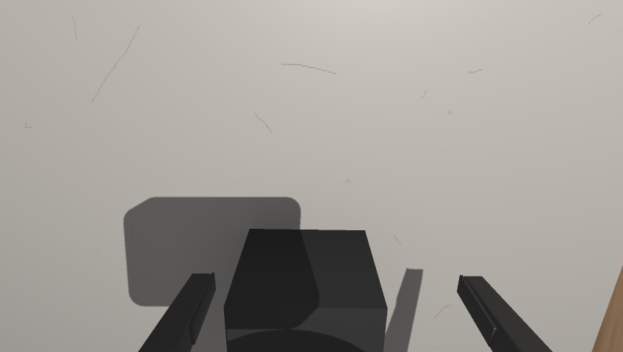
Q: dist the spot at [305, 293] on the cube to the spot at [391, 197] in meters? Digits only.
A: 0.061
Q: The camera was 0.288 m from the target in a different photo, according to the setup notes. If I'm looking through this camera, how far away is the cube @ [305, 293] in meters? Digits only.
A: 0.125
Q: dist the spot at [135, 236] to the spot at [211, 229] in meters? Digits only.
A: 0.036
